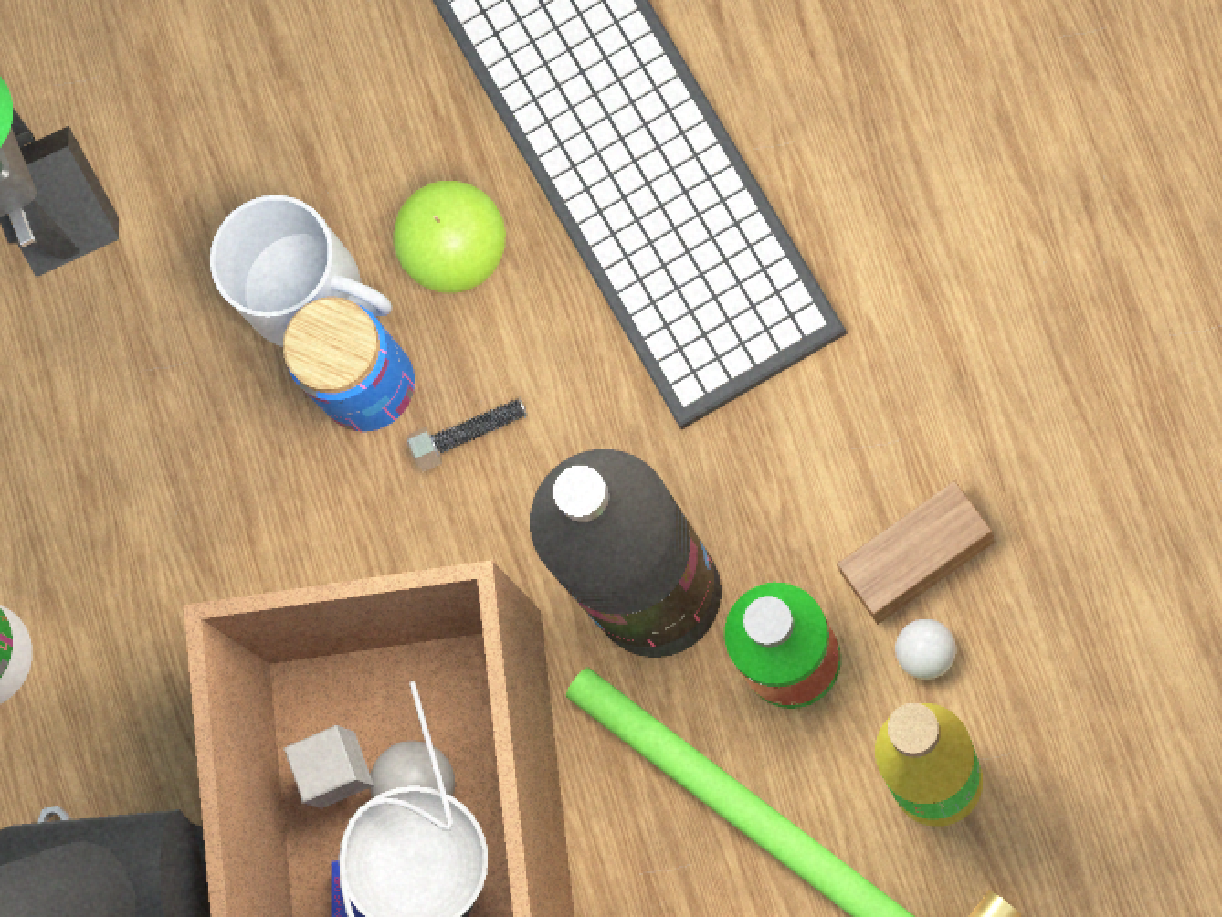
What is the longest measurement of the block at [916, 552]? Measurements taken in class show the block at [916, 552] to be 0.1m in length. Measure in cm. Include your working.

Physical span ≈ 10.0 cm (given)
No estimate is needed, so the answer is 10.0 cm.
